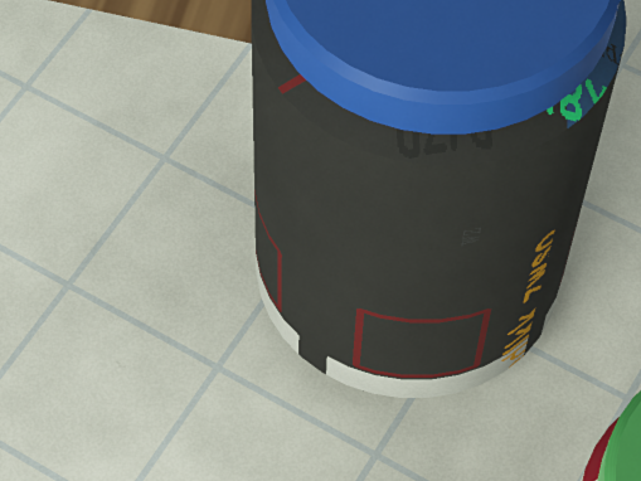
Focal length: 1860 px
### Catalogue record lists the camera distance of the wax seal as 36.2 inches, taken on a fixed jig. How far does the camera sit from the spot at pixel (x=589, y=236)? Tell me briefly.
Maybe 21 inches.

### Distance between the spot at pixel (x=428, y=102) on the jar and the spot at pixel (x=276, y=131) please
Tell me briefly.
Somewhere around 2 inches.

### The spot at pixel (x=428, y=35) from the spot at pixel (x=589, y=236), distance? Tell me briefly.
Around 6.1 inches.

